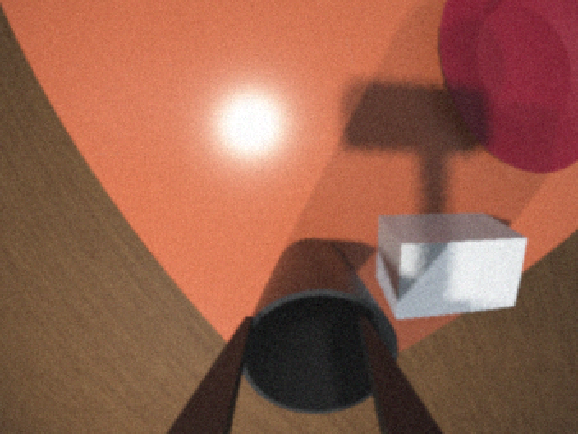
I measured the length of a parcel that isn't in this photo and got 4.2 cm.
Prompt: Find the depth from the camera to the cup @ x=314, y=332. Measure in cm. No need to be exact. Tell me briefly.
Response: The cup @ x=314, y=332 is at a depth of 24 cm.

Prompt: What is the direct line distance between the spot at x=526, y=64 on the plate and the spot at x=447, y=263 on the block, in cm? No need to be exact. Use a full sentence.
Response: From the spot at x=526, y=64 on the plate to the spot at x=447, y=263 on the block it is 18 cm.

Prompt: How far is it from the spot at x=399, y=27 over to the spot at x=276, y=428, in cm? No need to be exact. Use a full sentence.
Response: The direct distance between the spot at x=399, y=27 and the spot at x=276, y=428 works out to 146 cm.

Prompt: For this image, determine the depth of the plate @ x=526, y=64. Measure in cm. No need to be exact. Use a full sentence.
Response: The distance from the camera to the plate @ x=526, y=64 is 22 cm.

